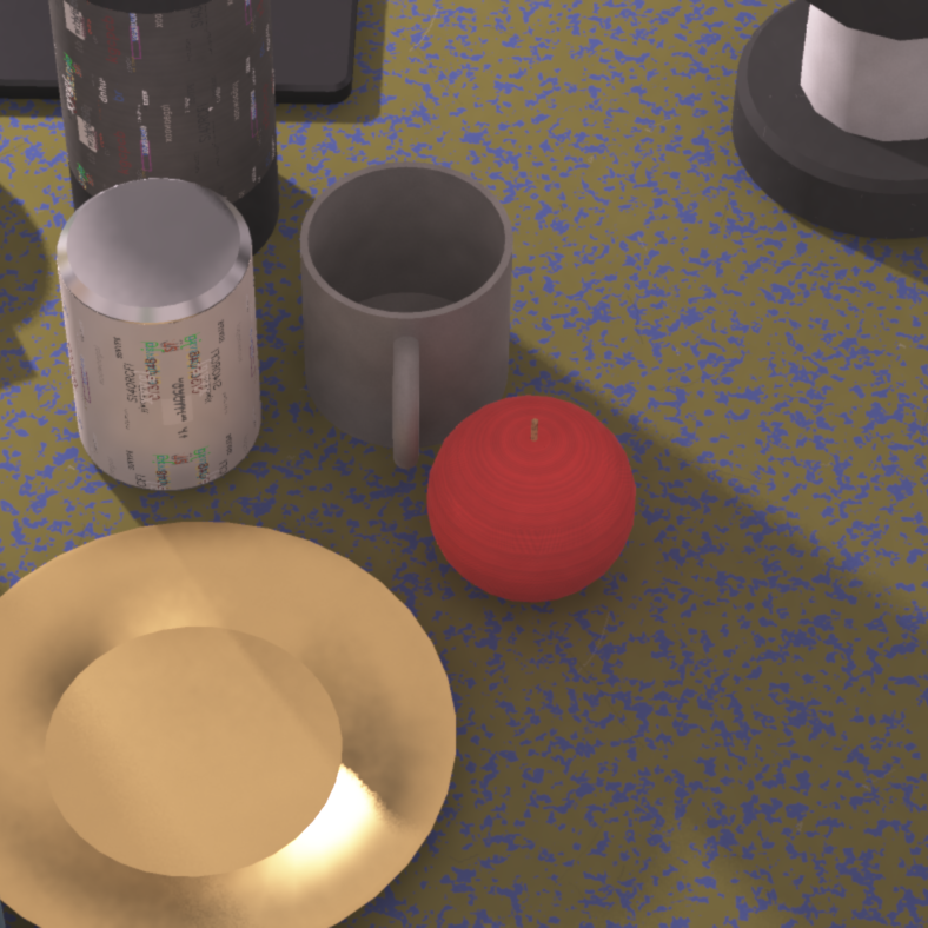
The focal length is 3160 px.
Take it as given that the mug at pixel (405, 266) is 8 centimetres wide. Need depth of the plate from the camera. approx. 117.6 centimetres
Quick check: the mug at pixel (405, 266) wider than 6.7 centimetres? yes
